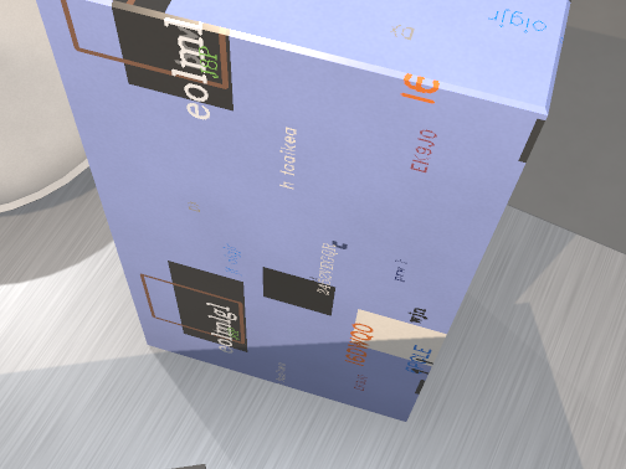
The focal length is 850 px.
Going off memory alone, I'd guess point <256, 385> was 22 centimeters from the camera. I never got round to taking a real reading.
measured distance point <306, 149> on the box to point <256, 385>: 13.6 centimeters
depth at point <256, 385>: 28.3 centimeters
